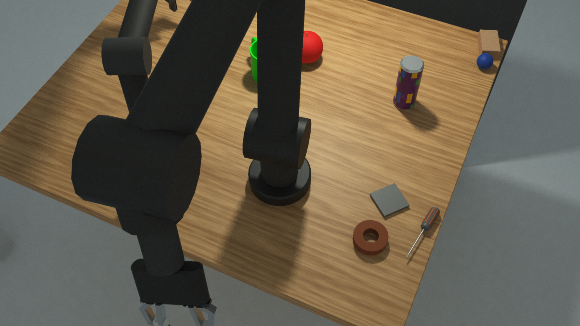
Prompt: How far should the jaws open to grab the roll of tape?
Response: I'd estimate 70 millimetres.

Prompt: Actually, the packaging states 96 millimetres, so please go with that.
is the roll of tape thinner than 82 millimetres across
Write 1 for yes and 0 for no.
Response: 0

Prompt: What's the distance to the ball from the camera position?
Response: 1976 millimetres from the camera.

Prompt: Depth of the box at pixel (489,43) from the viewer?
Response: The depth is 2030 millimetres.

